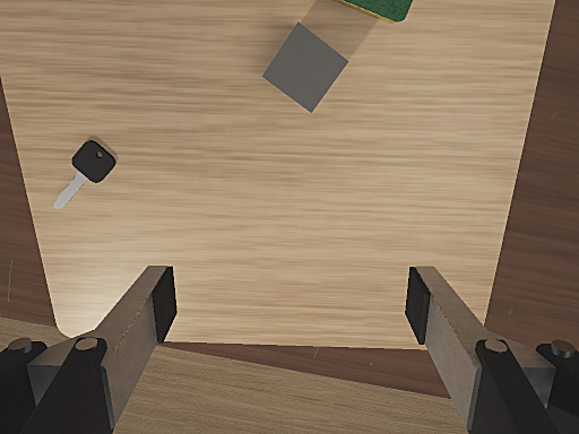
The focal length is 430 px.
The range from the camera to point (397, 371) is 315 millimeters.
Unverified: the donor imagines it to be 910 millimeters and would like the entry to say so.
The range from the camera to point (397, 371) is 315 millimeters.
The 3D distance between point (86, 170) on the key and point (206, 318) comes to 126 millimeters.
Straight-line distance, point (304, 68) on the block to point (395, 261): 139 millimeters.
